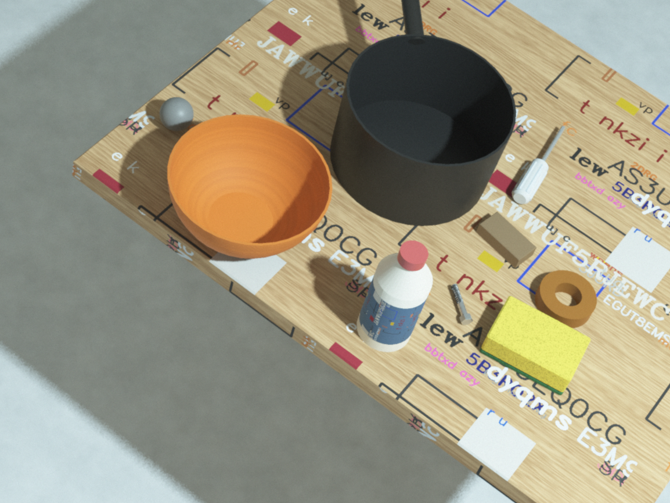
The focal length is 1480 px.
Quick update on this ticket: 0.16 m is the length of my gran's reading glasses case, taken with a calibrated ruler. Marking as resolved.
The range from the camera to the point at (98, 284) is 2.32 m.
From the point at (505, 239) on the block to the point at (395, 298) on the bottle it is 0.24 m.
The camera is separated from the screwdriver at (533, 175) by 1.78 m.
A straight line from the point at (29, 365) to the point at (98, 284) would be 0.18 m long.
